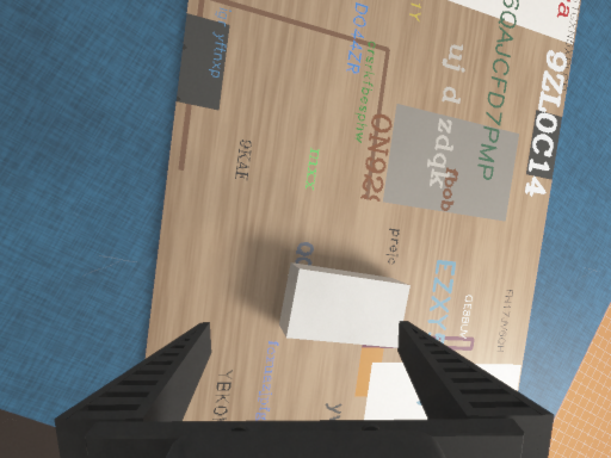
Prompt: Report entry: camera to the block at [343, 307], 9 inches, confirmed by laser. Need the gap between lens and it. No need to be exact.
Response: 9 inches.

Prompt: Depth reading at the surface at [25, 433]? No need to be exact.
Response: 24 inches.

